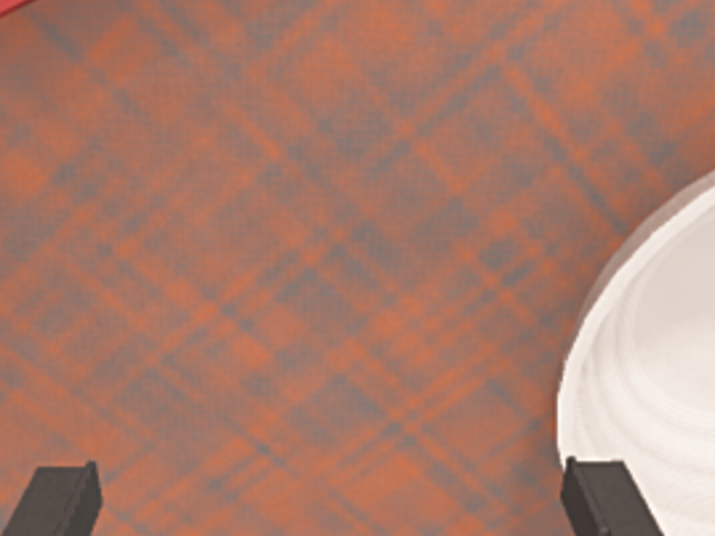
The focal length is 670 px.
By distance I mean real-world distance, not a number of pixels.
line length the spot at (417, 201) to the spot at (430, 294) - 1 inch.
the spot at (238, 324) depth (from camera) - 6 inches.
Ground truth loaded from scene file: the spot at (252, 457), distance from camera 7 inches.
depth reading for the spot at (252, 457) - 7 inches.
